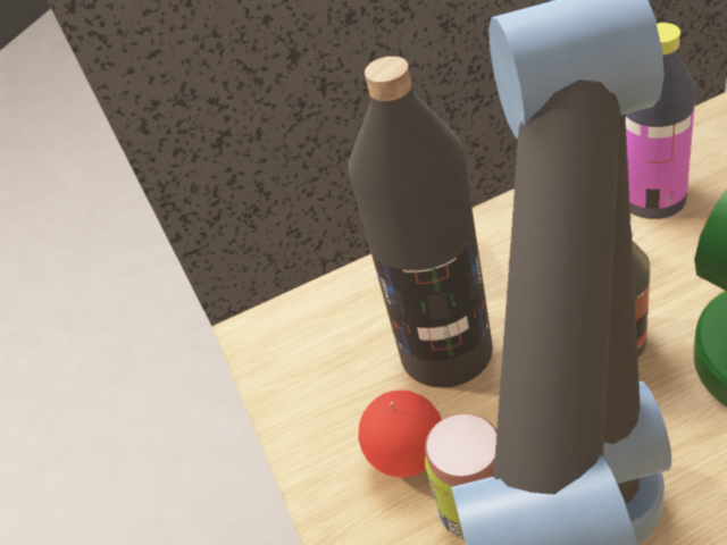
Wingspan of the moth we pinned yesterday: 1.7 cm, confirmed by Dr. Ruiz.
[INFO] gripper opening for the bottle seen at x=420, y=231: 8.5 cm.
